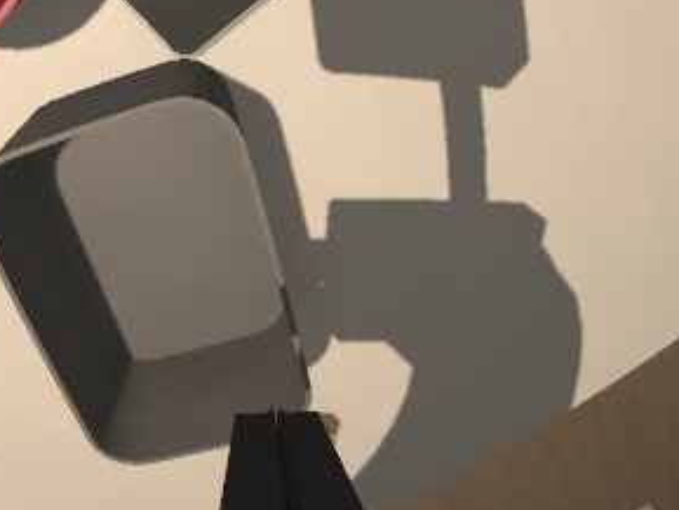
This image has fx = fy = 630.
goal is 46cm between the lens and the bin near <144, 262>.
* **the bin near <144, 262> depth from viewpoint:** 32.9cm
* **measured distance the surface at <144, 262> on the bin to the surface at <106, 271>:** 2.2cm
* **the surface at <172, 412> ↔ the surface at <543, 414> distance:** 28.2cm
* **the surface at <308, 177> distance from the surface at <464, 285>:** 12cm
